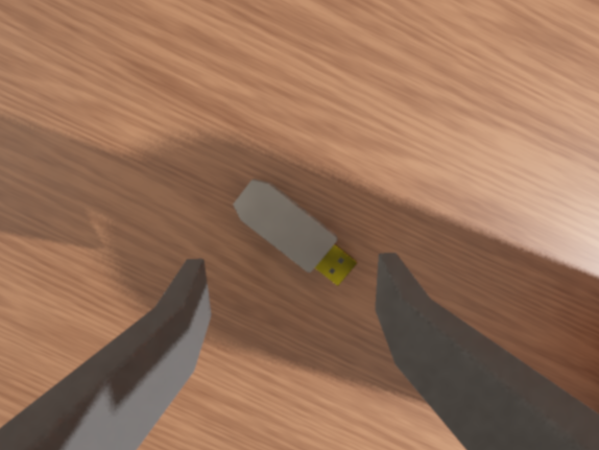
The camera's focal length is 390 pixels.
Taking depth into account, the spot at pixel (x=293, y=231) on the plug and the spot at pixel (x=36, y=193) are 0.105 m apart.
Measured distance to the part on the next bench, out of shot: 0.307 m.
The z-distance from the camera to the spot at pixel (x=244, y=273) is 0.157 m.
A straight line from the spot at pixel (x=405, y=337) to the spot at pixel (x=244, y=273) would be 0.076 m long.
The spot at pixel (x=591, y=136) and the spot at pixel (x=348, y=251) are 0.098 m apart.
